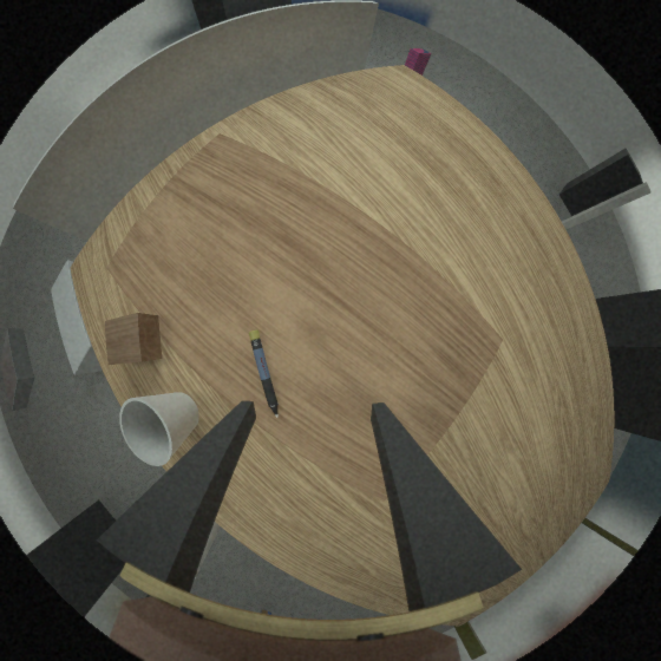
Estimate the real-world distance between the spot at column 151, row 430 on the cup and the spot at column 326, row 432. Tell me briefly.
About 205 mm apart.
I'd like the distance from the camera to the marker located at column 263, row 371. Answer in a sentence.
That's 234 mm.
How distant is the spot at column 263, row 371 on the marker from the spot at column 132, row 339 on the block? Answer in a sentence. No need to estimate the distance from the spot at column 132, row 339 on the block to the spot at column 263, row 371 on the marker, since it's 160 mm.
The answer is 160 mm.
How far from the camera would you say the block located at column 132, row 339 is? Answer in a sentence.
It's 199 mm away.
